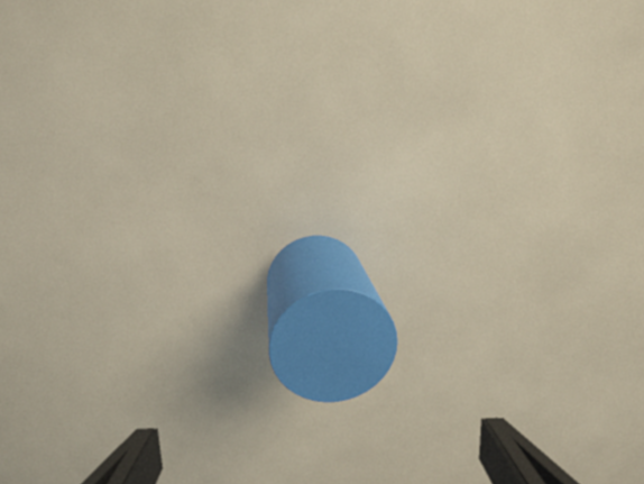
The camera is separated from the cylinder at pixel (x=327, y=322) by 185 mm.
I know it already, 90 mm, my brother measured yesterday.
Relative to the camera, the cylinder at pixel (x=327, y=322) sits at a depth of 90 mm.
